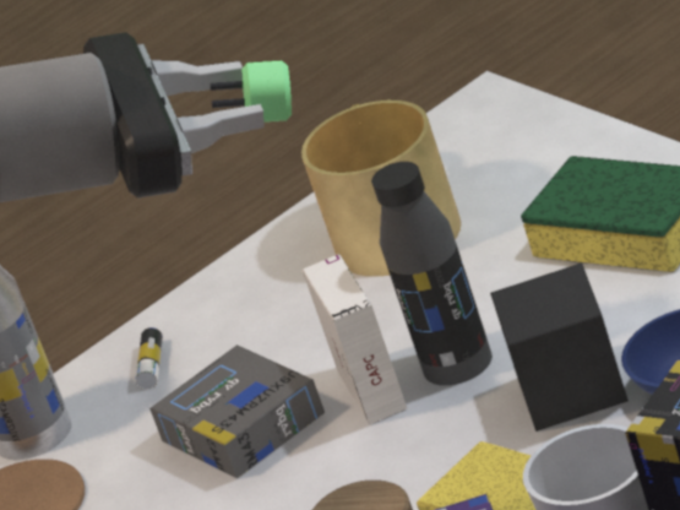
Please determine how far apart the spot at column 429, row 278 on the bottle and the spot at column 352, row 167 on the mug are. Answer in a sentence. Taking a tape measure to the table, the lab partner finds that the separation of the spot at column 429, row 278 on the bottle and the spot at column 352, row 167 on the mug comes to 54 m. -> That 54 m doesn't fit this picture. I'd estimate 0.23 m.
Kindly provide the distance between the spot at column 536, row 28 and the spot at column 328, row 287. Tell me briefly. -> approx 1.71 m
